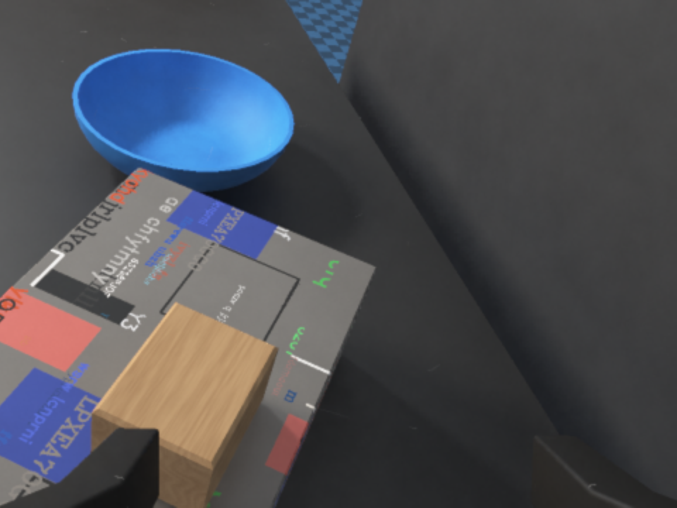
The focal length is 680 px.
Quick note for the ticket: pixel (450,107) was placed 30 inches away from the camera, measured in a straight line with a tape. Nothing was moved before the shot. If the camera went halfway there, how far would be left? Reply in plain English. That would be 15 inches.
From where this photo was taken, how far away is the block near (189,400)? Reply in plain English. Along the camera's viewing axis, the block near (189,400) is 10.2 inches out.
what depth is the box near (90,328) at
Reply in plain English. The range from the camera to the box near (90,328) is 12.7 inches.
